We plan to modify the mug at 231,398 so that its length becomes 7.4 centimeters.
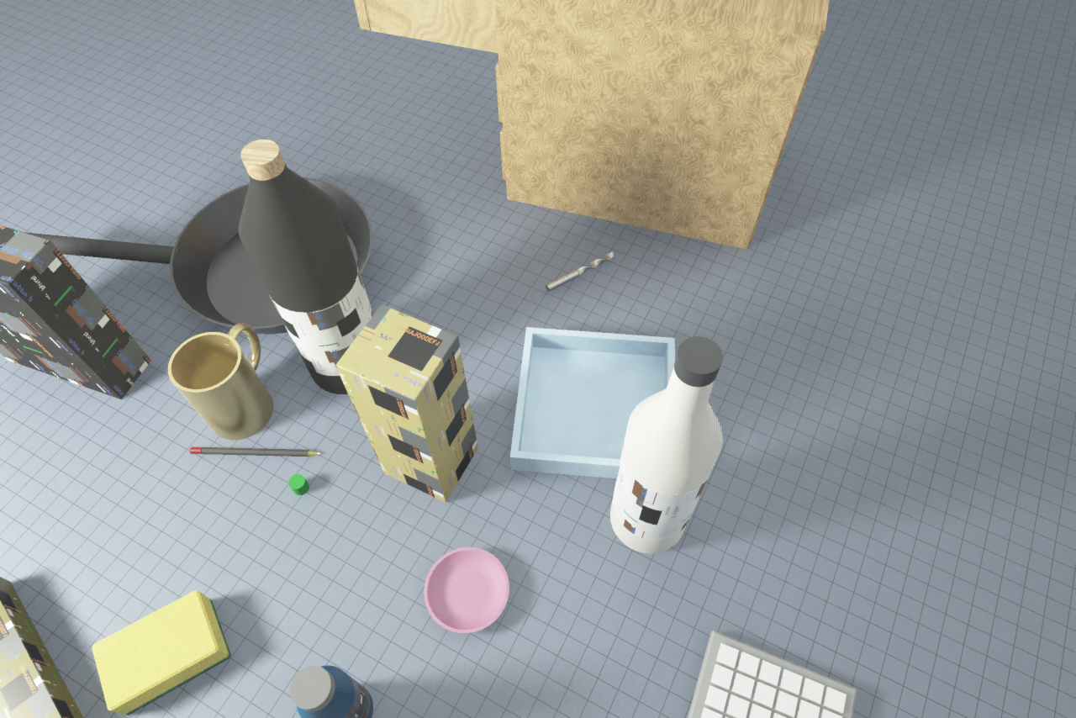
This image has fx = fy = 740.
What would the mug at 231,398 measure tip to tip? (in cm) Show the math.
Depth ≈ 76.7 cm
Edges: (207, 333), (236, 440)
Apparent span = √((236 - 207)² + (440 - 333)²) = 111 px
Physical span = depth × apparent span / focal length = 76.7 × 111 / 740 = 11.5 cm
